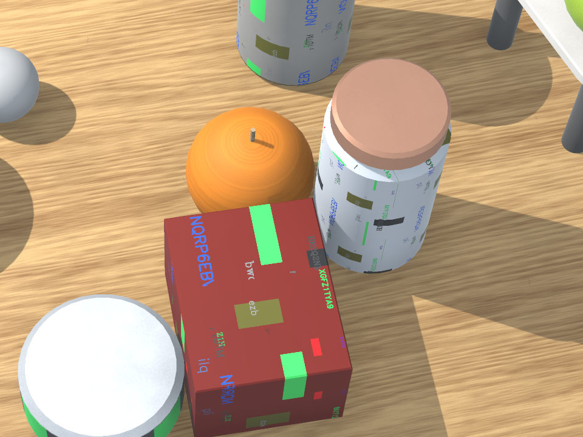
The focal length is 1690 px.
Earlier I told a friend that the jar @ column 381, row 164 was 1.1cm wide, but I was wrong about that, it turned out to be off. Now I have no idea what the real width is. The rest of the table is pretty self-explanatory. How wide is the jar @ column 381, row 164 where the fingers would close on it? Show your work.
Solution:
Distance ≈ 85.5 cm
Endpoints: (320, 150), (439, 181)
Apparent size = √((439 - 320)² + (181 - 150)²) = 123 px
Physical size = distance · apparent size / focal length = 85.5 · 123 / 1690 = 6.2 cm
